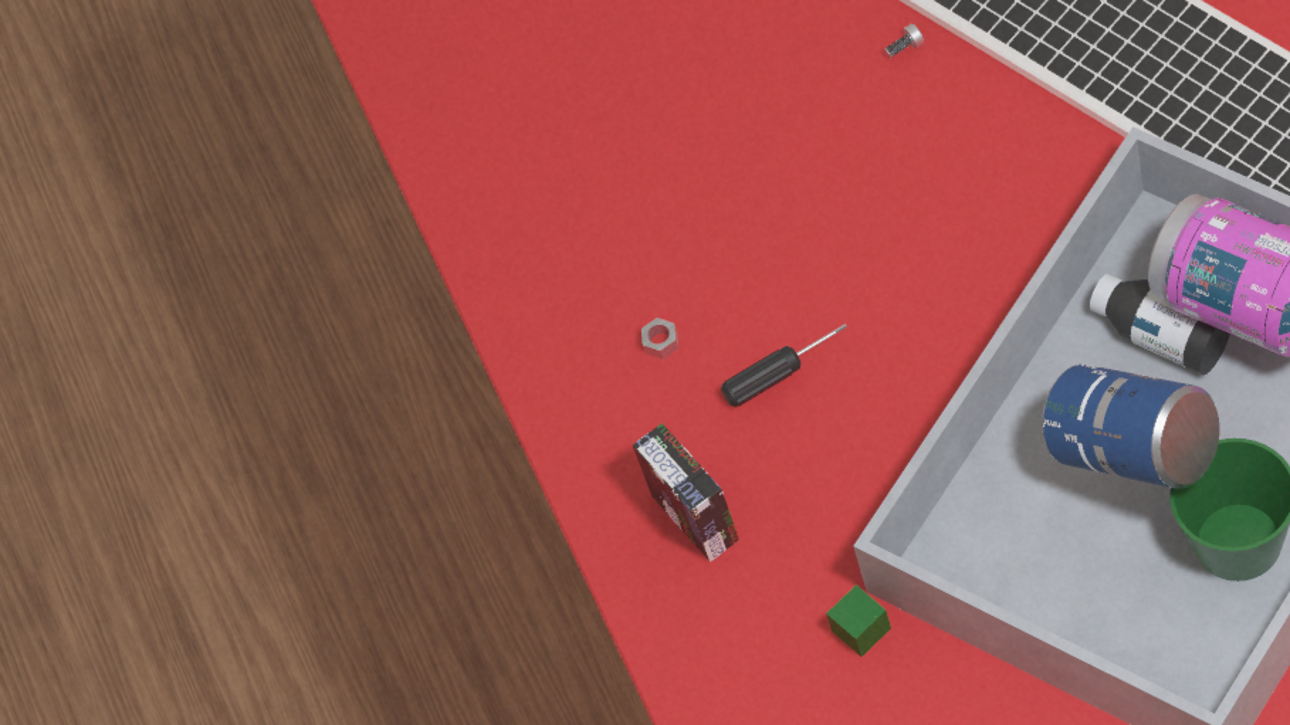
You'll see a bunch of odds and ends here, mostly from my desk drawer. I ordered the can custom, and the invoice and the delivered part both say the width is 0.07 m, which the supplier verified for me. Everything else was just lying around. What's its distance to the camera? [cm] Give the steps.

True span = 7.0 cm (your figure)
Edge pixels: (1120, 476), (1141, 374)
Span in the image = sqrt((1141 - 1120)**2 + (476 - 374)**2) = 104 px
Focal length ~ 3880 px
Depth = focal length * true span / span in the image = 3880 * 7.0 / 104 = 261.2 cm
